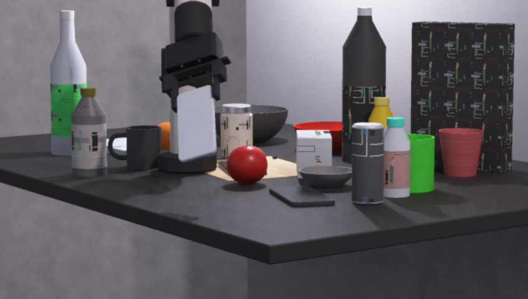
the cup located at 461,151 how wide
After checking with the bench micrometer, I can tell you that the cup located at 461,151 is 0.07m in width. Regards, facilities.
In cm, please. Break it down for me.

True size: about 7.0 cm (from the question)
There's nothing to calculate: the width is 7.0 cm.
